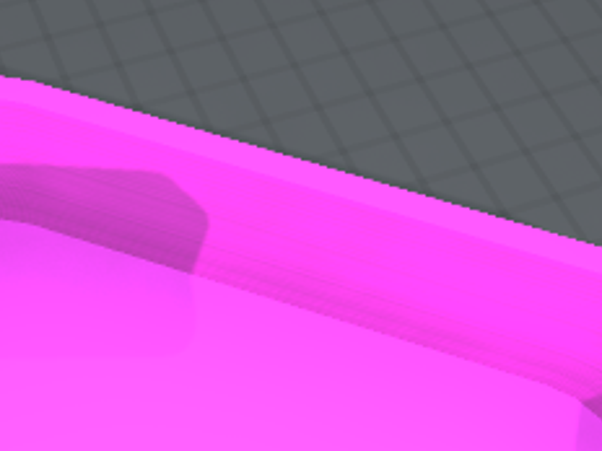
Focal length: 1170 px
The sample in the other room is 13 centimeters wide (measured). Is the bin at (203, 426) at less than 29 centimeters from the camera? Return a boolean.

false

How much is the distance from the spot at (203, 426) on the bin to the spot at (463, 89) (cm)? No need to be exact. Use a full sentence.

The direct distance between the spot at (203, 426) on the bin and the spot at (463, 89) works out to 16 centimeters.

